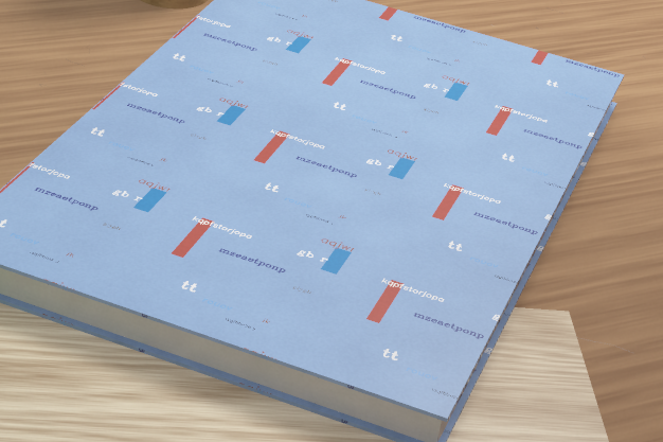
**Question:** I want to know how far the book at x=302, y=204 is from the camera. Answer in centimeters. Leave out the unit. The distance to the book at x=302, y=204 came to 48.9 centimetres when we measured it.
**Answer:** 48.9

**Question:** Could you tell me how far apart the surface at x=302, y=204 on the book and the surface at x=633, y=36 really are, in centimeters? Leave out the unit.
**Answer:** 21.7

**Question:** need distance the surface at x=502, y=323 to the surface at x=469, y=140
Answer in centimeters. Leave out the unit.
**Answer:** 8.5

